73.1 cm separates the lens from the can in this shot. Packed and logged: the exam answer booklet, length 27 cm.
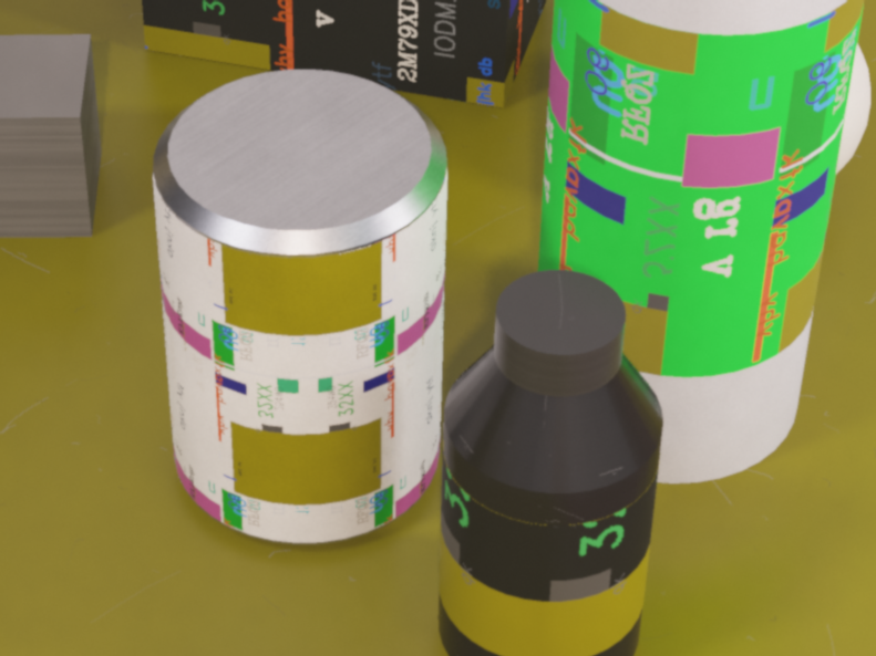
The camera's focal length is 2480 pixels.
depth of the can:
73.1 cm
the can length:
15.2 cm
